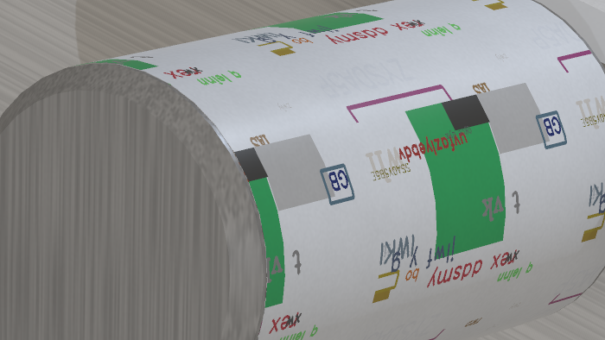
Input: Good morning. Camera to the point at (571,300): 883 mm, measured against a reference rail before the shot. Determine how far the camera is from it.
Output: 883 mm
